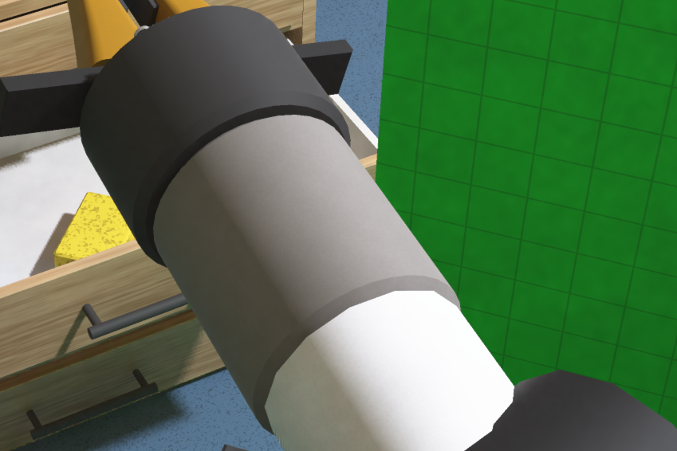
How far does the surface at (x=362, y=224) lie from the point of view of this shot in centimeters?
43 cm.
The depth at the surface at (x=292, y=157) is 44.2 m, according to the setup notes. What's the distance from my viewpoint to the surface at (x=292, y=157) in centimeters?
Roughly 44.2 cm. The 44.2 m figure must have the wrong number or unit.
